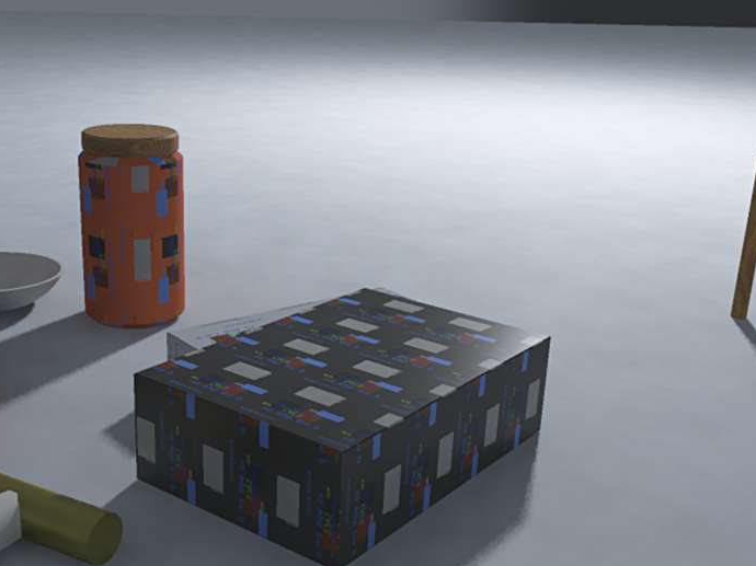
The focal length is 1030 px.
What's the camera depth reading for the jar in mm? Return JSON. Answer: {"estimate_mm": 787}
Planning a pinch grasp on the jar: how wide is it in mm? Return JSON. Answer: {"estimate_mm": 79}
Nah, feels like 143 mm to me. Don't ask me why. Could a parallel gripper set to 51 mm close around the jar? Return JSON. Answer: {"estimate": false}
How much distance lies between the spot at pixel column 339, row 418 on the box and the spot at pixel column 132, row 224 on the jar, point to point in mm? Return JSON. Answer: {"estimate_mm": 334}
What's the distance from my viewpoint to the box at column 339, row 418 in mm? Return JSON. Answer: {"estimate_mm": 519}
